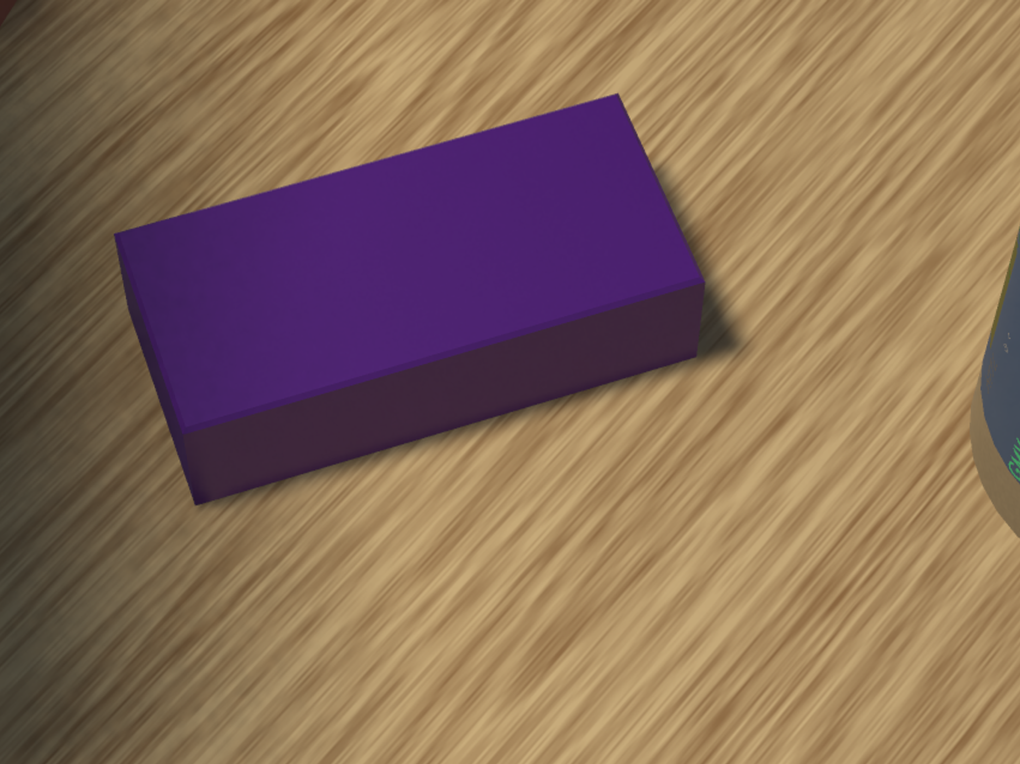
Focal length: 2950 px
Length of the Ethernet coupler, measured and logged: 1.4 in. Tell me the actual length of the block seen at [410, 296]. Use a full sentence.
The span of the block seen at [410, 296] along its longest direction is 3.9 in.
